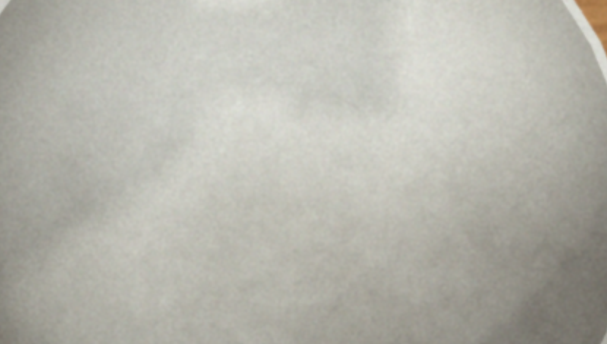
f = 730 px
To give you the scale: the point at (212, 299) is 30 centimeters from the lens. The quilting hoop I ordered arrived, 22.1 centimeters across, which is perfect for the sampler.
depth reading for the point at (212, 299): 30 centimeters
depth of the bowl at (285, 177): 30.8 centimeters
